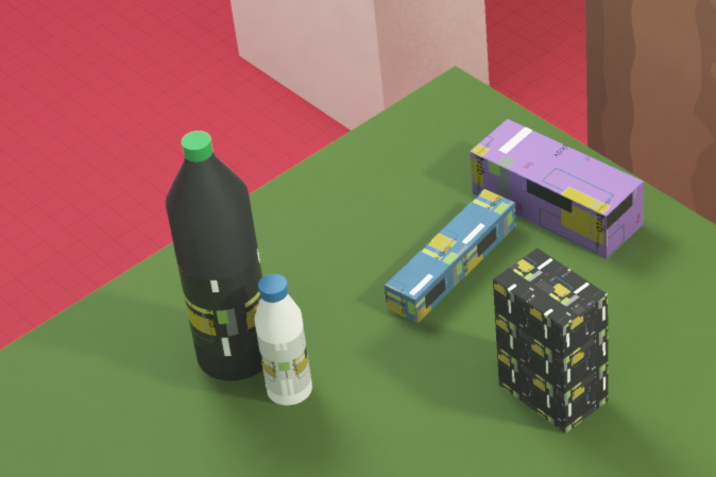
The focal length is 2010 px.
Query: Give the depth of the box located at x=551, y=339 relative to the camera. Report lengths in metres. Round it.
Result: 2 meters
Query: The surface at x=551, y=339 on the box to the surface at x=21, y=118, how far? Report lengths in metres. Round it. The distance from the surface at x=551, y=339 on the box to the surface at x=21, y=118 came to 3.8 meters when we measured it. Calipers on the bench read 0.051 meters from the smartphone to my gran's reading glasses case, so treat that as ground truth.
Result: 3.8 meters
